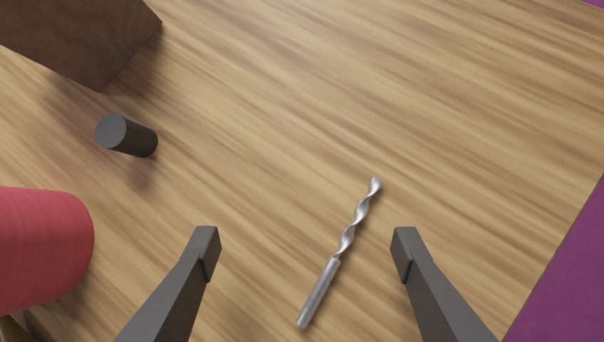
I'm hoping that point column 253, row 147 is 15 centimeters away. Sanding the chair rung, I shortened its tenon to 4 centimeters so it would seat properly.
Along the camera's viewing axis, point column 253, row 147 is 14.6 centimeters out.
